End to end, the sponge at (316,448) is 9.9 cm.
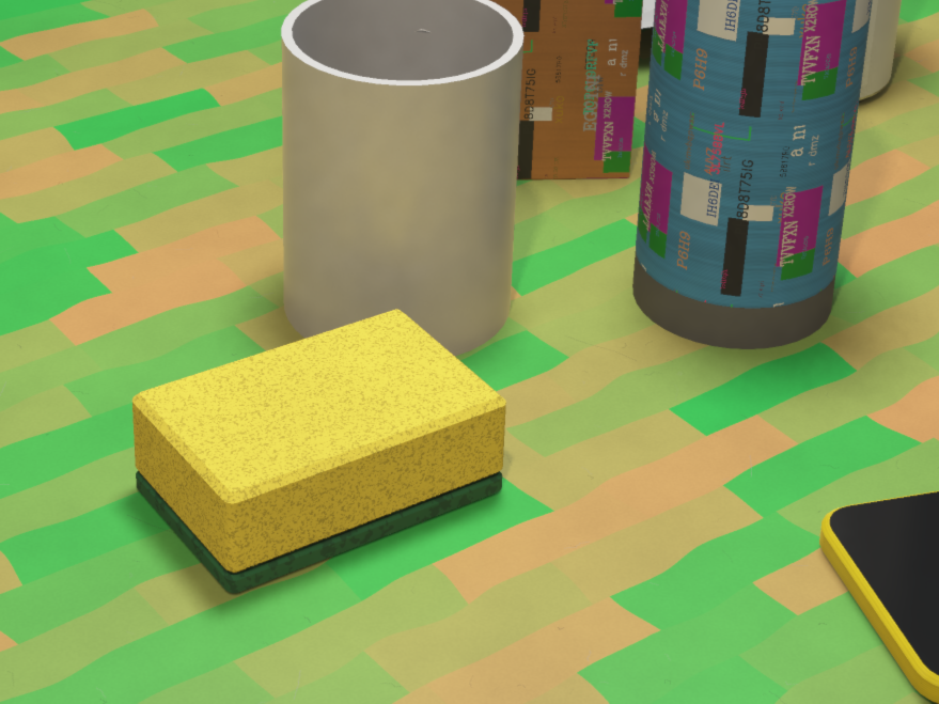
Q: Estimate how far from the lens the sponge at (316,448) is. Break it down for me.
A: True size ≈ 9.9 cm (given)
Endpoints: (151, 504), (495, 392)
Size in the image = √((495 - 151)² + (504 - 392)²) = 362 px
Focal length ≈ 2190 px
Distance from the camera = focal length × true size / size in the image = 2190 × 9.9 / 362 = 59.9 cm
